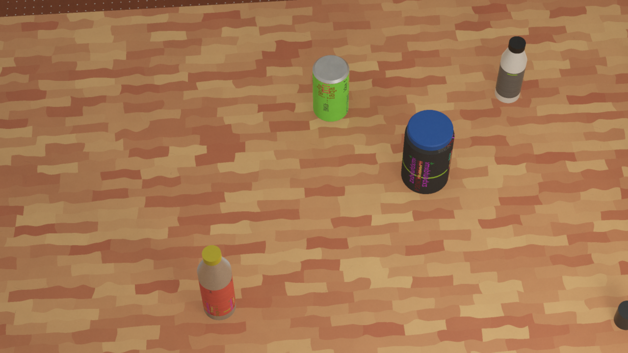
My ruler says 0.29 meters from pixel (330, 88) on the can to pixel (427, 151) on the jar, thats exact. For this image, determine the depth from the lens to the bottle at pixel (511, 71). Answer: about 2.77 meters
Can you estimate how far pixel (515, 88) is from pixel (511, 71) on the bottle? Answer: about 0.07 meters
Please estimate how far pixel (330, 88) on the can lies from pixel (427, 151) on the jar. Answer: 0.29 meters
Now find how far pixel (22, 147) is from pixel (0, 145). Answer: about 0.05 meters
